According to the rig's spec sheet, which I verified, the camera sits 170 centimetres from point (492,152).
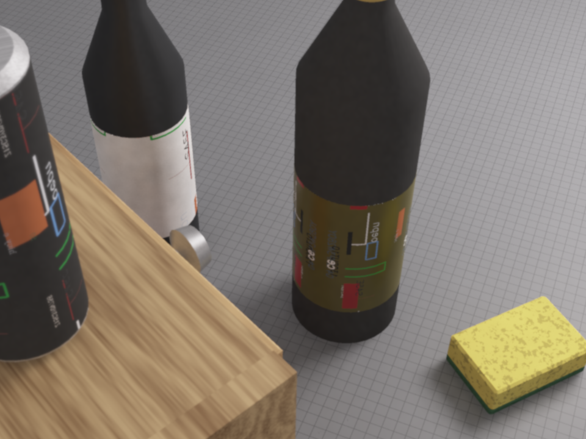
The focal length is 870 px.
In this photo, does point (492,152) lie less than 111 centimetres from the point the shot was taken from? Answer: no
